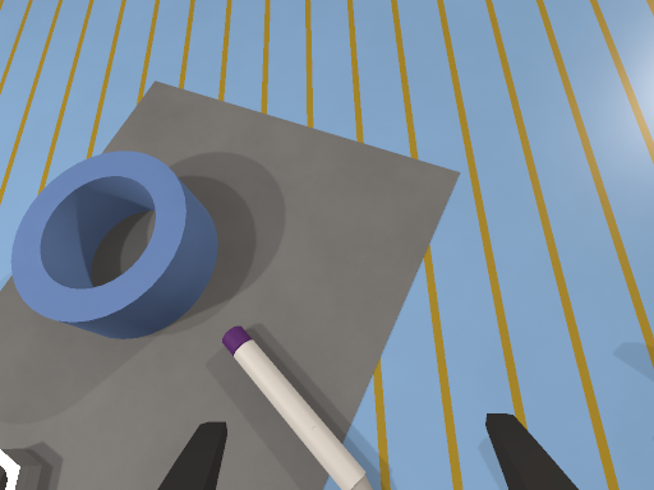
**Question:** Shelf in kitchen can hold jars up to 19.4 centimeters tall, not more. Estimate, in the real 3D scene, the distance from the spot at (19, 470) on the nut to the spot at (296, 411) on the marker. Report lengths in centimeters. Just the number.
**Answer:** 16.3

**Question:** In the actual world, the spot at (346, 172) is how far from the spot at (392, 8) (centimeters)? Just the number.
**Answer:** 16.2

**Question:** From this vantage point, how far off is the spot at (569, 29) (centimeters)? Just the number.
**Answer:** 32.8

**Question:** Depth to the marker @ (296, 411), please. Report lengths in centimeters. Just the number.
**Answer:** 24

